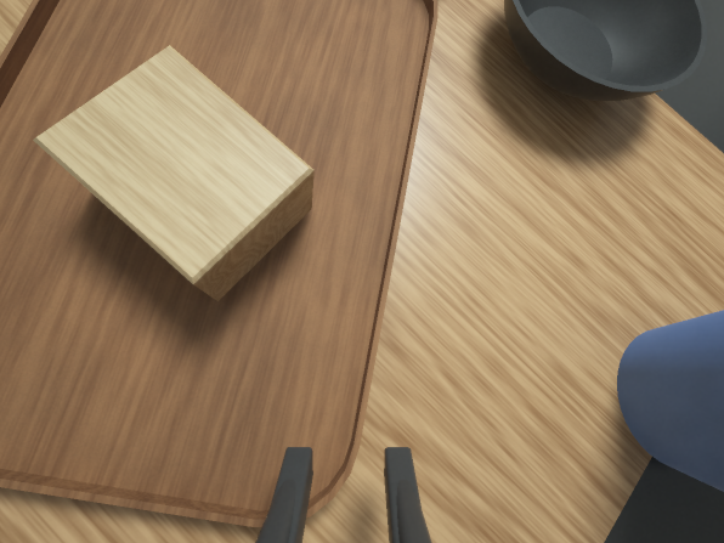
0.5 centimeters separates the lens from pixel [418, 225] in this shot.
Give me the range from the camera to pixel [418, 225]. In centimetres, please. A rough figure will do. It looks closer to 16 centimeters, so I'd double-check that 0.5 centimeters.
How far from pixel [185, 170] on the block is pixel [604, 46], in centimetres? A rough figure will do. The distance is about 23 centimeters.
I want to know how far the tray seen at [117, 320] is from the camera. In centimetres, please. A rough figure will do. 13 centimeters, roughly.
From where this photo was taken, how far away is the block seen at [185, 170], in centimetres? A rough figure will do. Approximately 11 centimeters.
